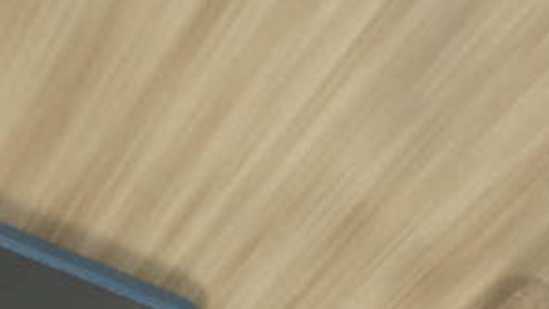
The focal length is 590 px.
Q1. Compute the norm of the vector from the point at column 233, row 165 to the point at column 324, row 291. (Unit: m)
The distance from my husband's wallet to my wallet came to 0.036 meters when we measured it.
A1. 0.049 meters

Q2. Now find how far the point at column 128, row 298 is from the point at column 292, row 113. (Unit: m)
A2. 0.075 meters

